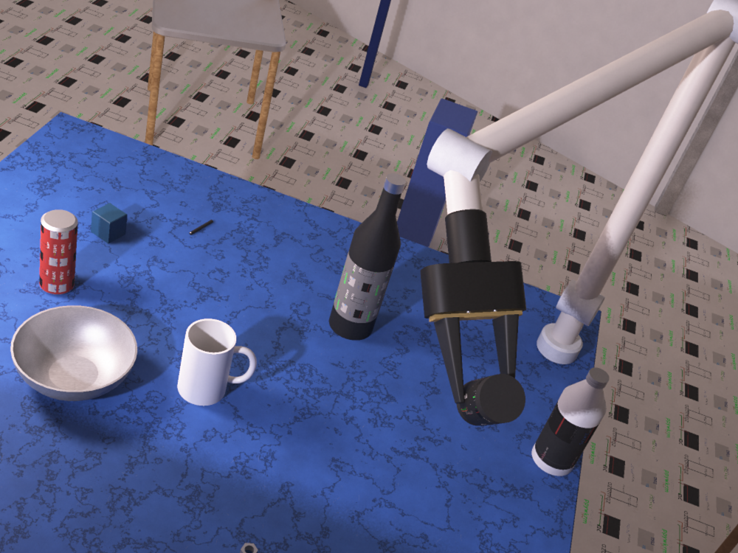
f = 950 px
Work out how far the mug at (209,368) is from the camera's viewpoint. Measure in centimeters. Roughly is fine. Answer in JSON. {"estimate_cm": 134}
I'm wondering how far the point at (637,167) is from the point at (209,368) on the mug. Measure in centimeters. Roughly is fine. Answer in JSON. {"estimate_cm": 72}
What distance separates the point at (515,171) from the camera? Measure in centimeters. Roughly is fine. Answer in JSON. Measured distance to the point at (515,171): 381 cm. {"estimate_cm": 381}
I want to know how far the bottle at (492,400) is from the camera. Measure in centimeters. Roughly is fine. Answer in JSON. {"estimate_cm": 108}
